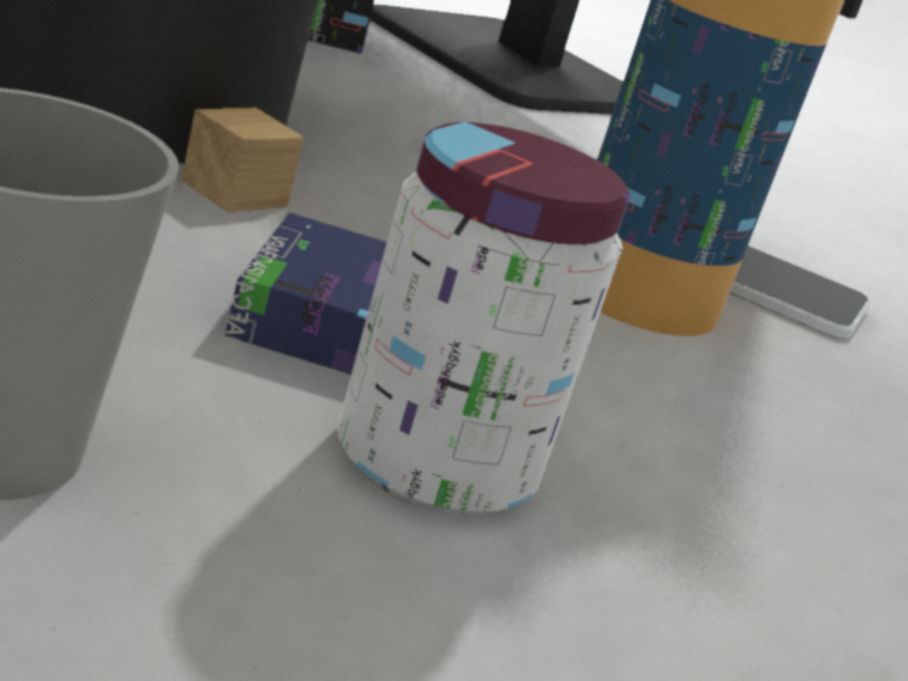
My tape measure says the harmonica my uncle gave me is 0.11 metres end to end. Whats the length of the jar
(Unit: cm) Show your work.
Depth ~ 47.3 cm
Edge pixels: (416, 503), (539, 136)
Span in pixels = sqrt((539 - 416)**2 + (503 - 136)**2) = 387 px
Focal length ~ 1350 px
True span = depth * span in pixels / focal length = 47.3 * 387 / 1350 = 13.6 cm
